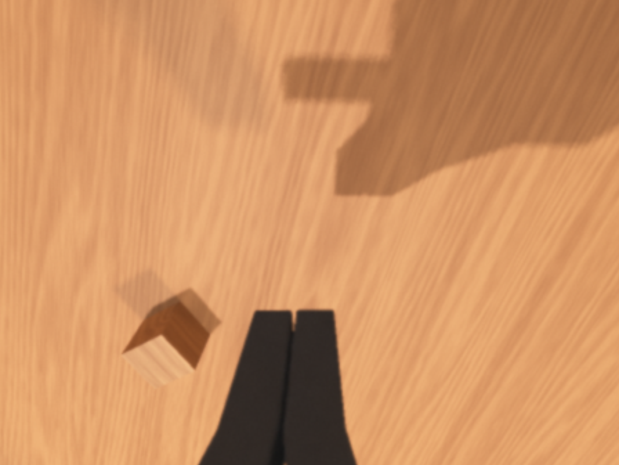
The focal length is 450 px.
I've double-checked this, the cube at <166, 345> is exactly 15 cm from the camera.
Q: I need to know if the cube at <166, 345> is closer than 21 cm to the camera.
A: Yes.
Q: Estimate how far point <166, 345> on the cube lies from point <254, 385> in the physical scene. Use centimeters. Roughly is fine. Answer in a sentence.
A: It comes to 8 cm.
